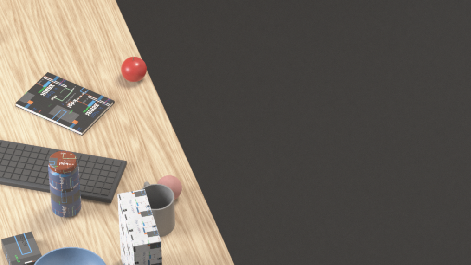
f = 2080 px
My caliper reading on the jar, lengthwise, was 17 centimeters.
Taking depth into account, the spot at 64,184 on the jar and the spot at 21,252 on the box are 19 centimeters apart.
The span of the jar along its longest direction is 17 centimeters.
